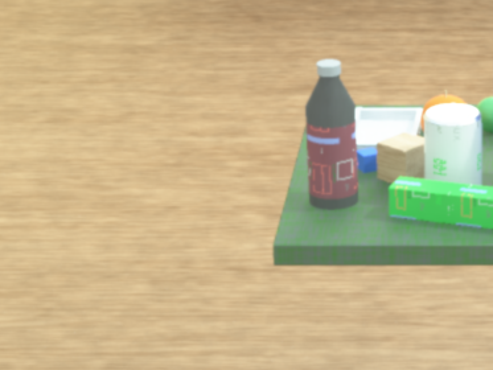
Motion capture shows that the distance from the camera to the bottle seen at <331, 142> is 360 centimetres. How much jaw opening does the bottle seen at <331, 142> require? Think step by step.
Depth ≈ 360.0 cm (from the question)
Edge pixels: (307, 135), (356, 133)
Size in pixels = √((356 − 307)² + (135 − 133)²) = 49 px
Focal length ≈ 2100 px
Real size = depth × size in pixels ÷ focal length = 360.0 × 49 ÷ 2100 = 8.4 cm
